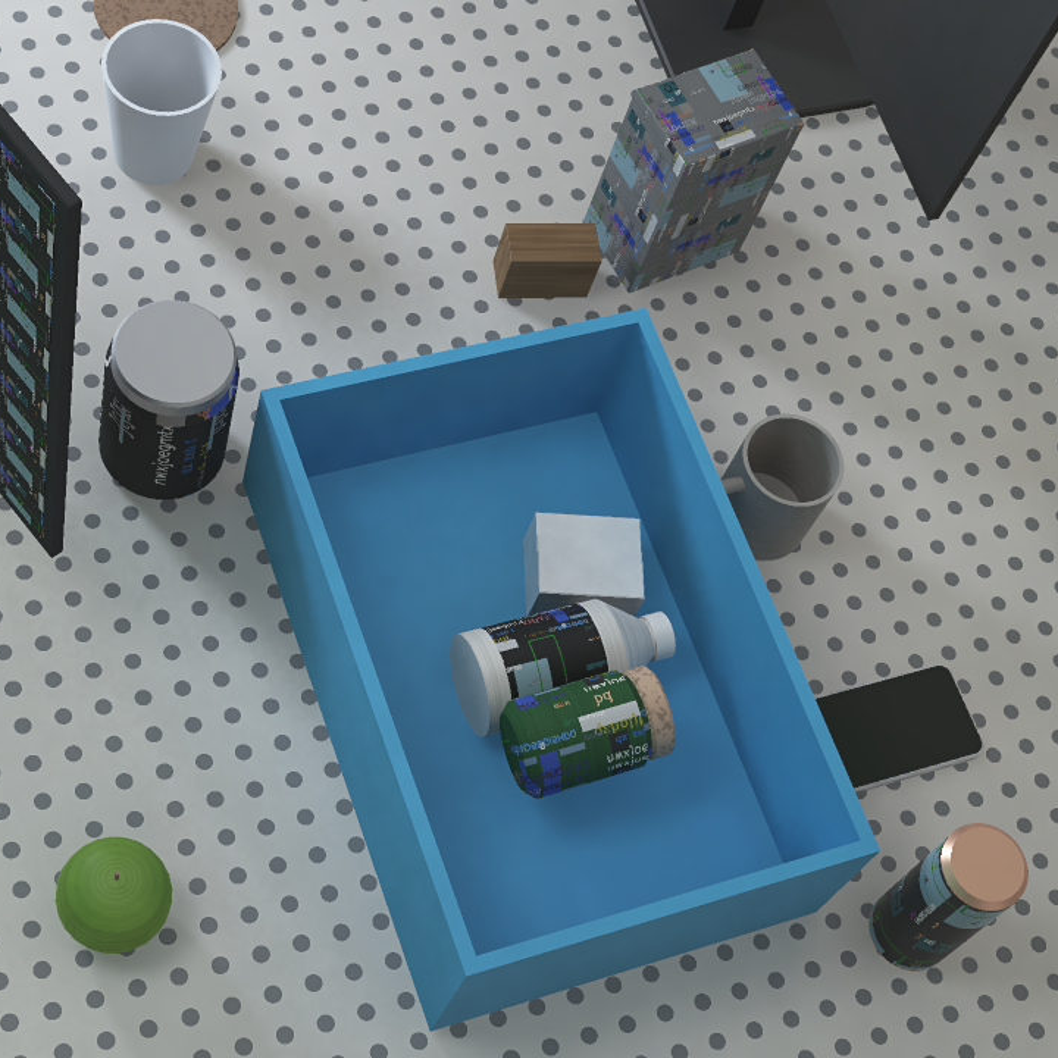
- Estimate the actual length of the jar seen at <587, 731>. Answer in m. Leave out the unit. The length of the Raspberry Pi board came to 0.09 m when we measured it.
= 0.1
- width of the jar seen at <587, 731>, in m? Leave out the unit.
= 0.06
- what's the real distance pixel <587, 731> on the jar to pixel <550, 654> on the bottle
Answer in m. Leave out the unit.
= 0.07
